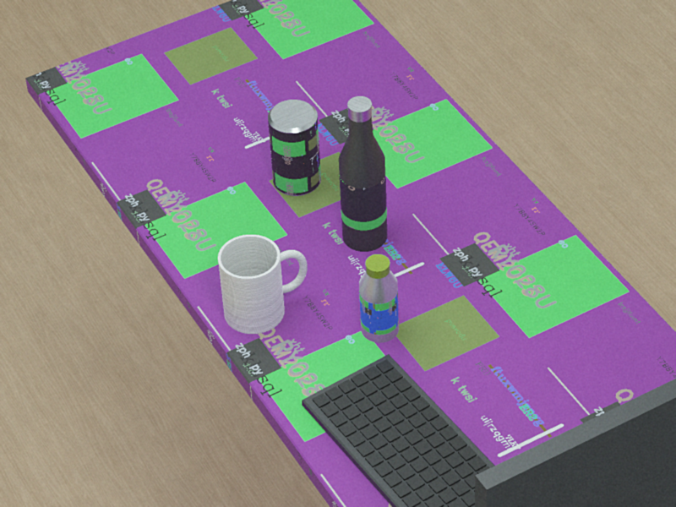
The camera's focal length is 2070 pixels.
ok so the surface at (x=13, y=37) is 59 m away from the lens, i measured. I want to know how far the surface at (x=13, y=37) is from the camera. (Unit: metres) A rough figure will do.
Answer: That 59 m doesn't fit this picture. I'd estimate 4.2 m.
